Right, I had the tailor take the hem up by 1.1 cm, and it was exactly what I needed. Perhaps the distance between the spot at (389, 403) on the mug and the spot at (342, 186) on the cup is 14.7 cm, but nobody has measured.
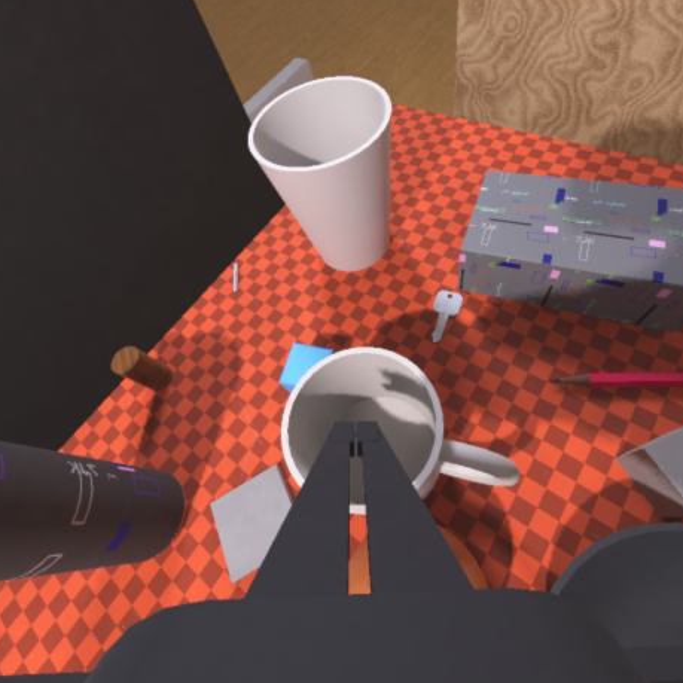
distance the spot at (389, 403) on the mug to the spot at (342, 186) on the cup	13.9 cm
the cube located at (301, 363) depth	24 cm
